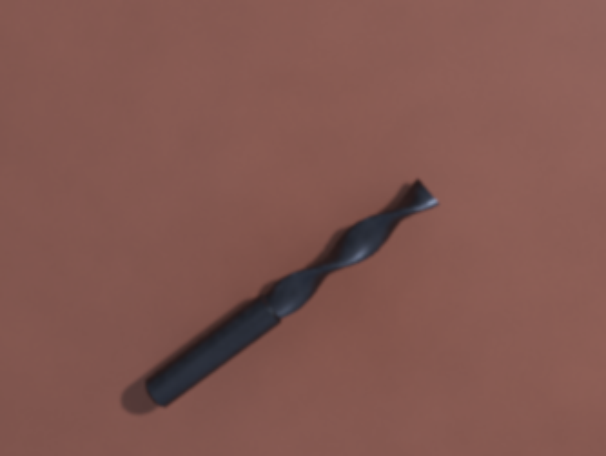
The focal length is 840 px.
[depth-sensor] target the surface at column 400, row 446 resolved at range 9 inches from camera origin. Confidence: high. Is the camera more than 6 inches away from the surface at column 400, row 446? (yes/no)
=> yes
